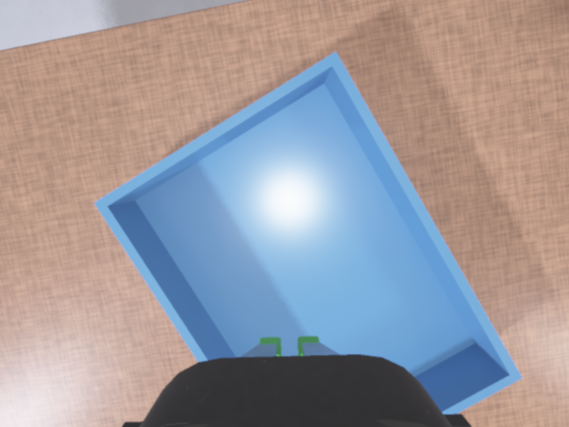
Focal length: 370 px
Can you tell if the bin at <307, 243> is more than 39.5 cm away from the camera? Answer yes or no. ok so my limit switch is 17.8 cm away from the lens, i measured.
No.
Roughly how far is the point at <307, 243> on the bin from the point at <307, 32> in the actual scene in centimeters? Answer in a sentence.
The vector from the point at <307, 243> on the bin to the point at <307, 32> has a length of 18.7 cm.
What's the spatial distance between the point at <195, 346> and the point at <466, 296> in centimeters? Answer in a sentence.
Measured in 3D, the distance from the point at <195, 346> to the point at <466, 296> is 21.7 cm.
